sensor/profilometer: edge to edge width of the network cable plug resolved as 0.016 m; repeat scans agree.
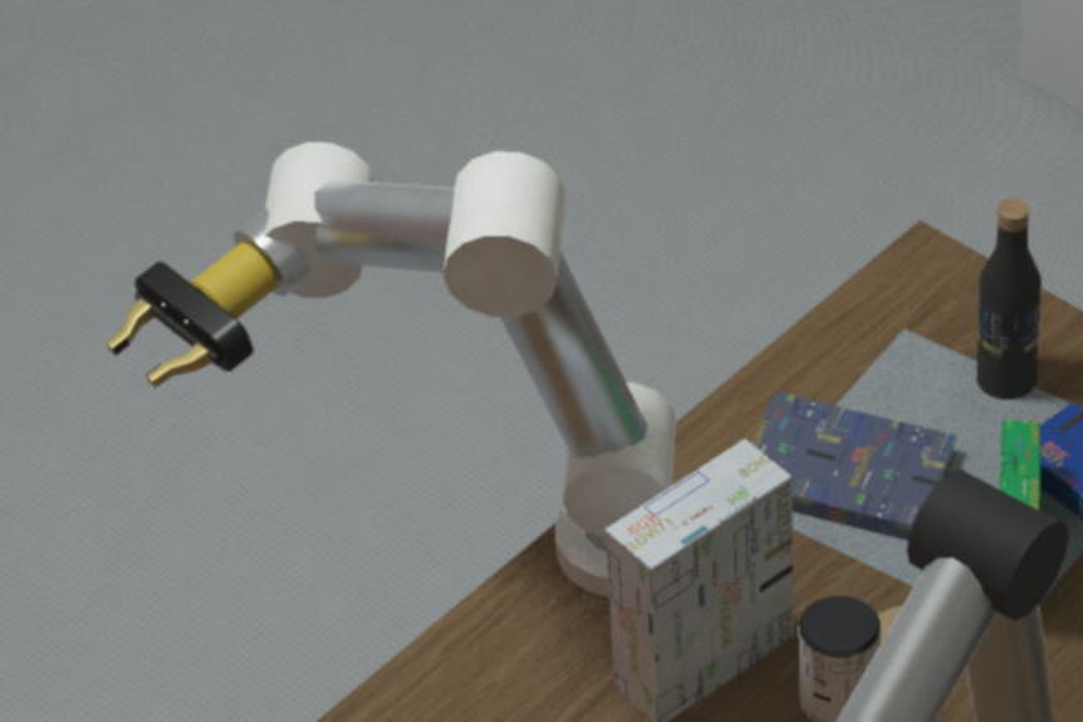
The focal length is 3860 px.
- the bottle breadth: 0.06 m
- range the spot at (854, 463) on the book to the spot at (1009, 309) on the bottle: 0.21 m
